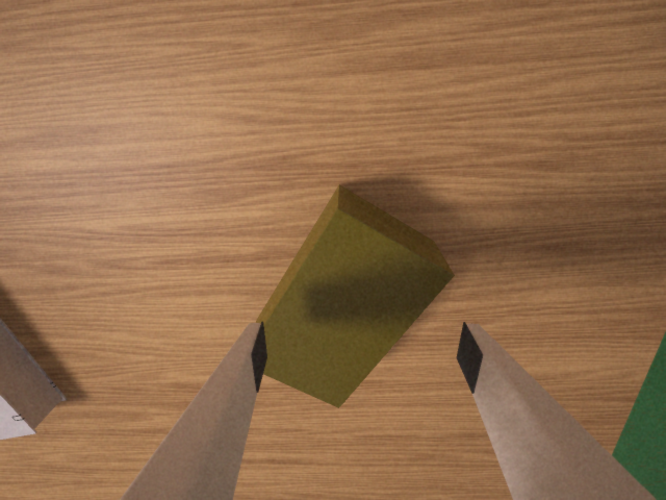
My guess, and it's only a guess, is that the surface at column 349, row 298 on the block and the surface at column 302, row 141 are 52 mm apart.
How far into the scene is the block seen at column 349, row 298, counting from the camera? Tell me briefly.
Estimated at 147 mm.

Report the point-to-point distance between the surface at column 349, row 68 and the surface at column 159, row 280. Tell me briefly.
roughly 148 mm

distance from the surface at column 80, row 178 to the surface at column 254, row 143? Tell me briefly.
The distance is about 90 mm.

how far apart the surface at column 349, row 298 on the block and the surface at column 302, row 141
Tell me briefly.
75 mm

